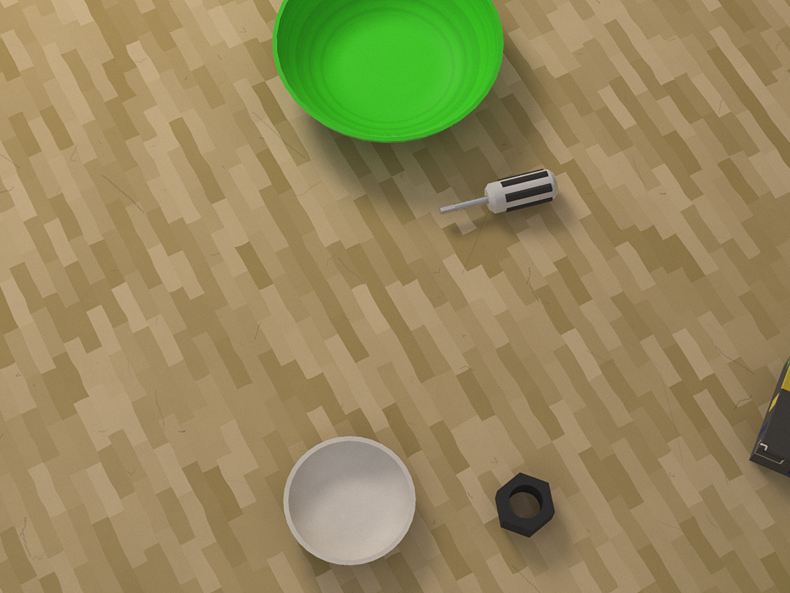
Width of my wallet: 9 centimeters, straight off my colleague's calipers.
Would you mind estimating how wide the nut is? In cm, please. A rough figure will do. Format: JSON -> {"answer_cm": 4}
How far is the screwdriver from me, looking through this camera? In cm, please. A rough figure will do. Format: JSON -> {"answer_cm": 96}
